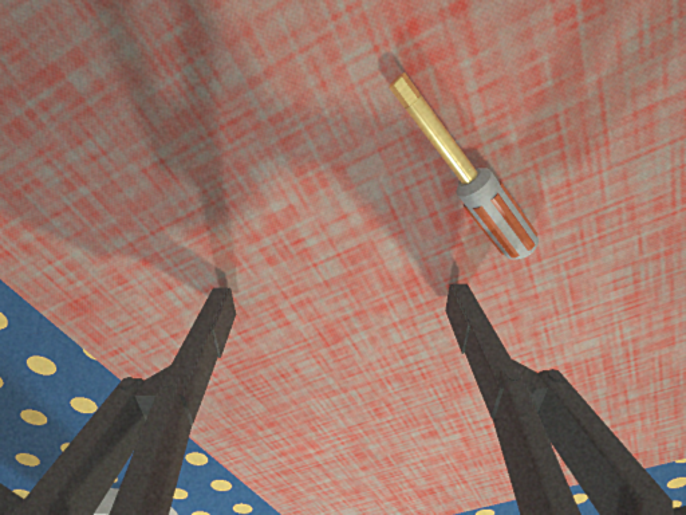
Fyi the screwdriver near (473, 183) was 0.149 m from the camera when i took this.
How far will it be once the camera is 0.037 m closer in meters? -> 0.112 m
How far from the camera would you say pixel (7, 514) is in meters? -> 0.399 m
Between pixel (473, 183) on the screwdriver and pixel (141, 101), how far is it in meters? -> 0.134 m
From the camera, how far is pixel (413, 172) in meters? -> 0.161 m
